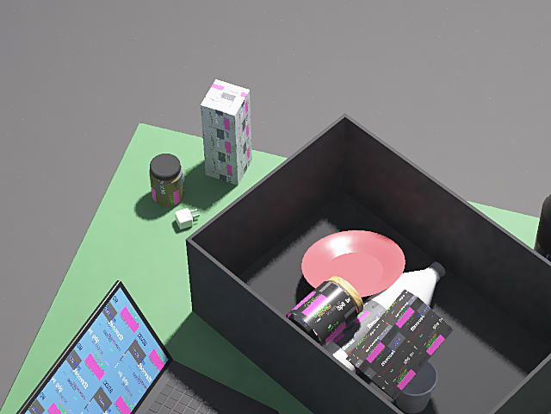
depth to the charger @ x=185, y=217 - 301 cm
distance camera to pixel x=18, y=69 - 411 cm
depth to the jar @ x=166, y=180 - 300 cm
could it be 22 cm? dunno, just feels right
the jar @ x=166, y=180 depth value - 300 cm
